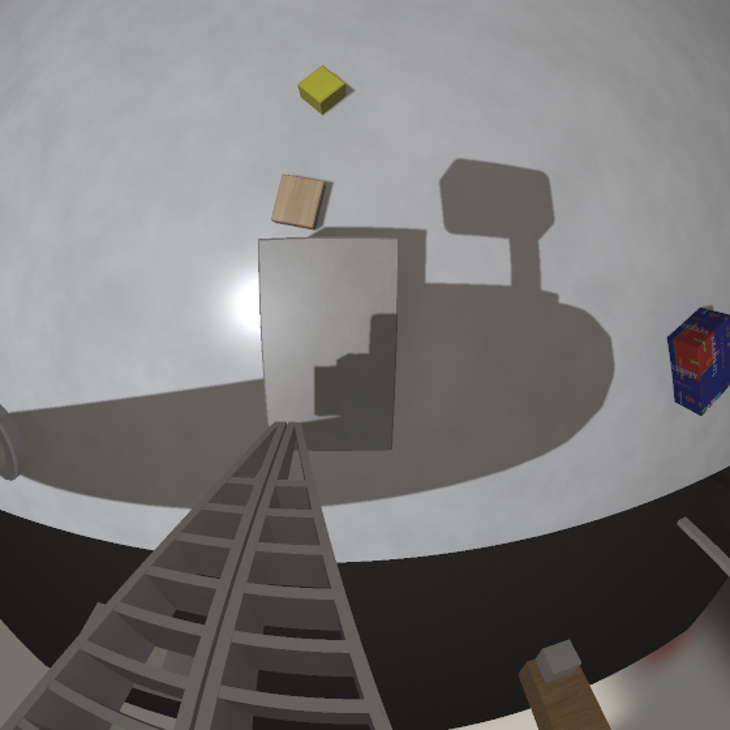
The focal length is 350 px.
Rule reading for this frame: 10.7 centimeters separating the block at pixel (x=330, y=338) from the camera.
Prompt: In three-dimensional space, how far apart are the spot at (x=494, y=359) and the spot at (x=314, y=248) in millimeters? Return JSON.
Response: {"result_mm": 115}

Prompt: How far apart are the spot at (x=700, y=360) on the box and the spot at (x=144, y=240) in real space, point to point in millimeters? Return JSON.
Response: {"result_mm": 331}

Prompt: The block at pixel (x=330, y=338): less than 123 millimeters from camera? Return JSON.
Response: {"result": true}

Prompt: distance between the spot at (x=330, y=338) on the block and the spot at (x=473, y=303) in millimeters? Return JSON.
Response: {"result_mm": 89}

